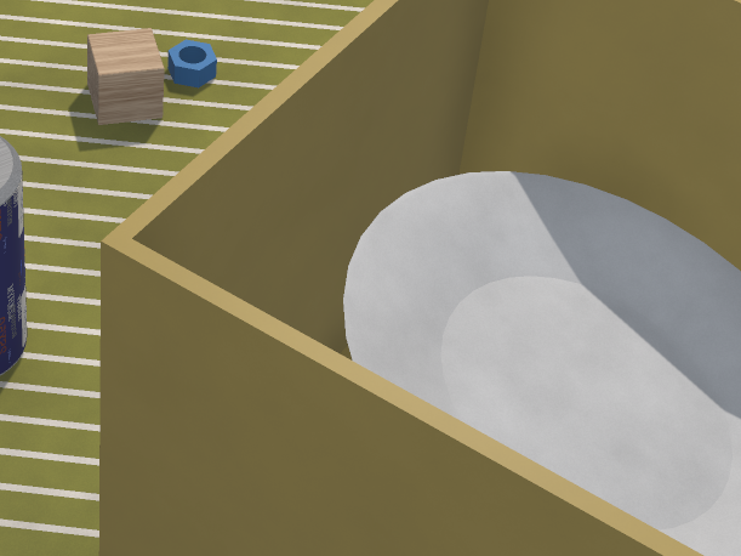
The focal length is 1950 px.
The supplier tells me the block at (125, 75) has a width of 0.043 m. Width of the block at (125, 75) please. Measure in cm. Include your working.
Real span = 4.3 cm (given)
No estimate is needed, so the answer is 4.3 cm.
